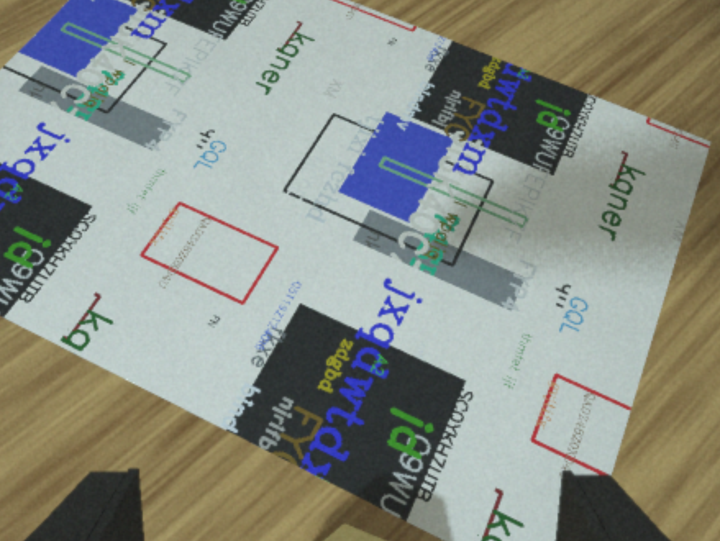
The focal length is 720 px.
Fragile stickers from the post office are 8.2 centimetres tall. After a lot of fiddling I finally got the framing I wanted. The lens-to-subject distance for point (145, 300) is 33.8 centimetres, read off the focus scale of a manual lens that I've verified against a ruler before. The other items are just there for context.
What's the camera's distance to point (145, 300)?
33.8 centimetres

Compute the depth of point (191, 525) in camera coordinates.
29.3 centimetres

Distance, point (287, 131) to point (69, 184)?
11.6 centimetres

